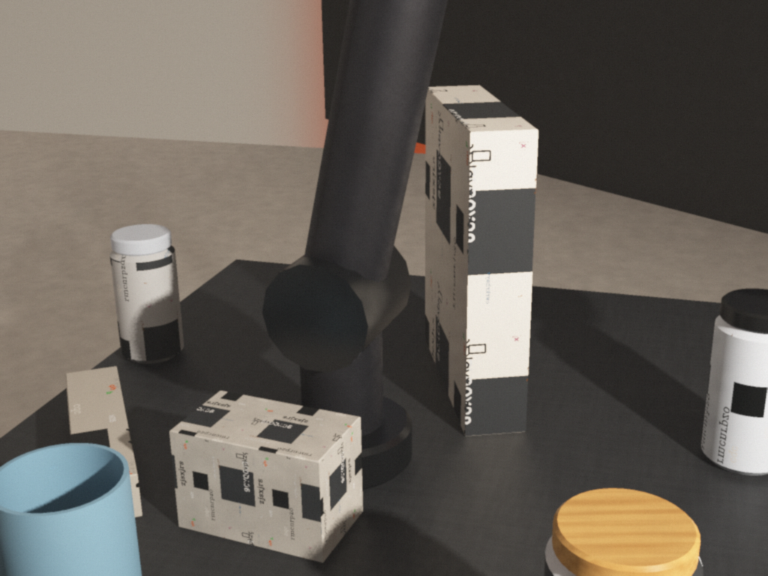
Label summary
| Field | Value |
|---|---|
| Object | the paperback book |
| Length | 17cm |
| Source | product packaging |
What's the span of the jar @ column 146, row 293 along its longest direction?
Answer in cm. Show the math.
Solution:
Depth ≈ 98.0 cm
Edge pixels: (139, 225), (155, 362)
Span in the image = √((155 − 139)² + (362 − 225)²) = 138 px
Focal length ≈ 1010 px
Real span = depth × span in the image ÷ focal length = 98.0 × 138 ÷ 1010 = 13.4 cm
